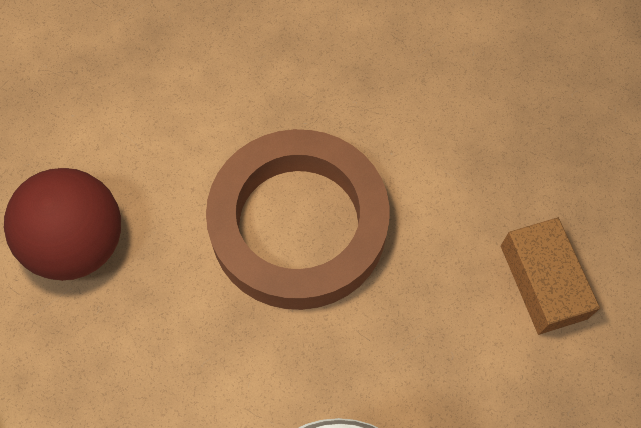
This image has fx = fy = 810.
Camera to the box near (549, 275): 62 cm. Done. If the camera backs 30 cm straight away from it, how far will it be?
92 cm
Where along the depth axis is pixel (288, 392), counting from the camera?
approximately 62 cm
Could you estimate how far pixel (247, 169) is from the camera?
approximately 66 cm
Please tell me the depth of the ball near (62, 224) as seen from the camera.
approximately 58 cm
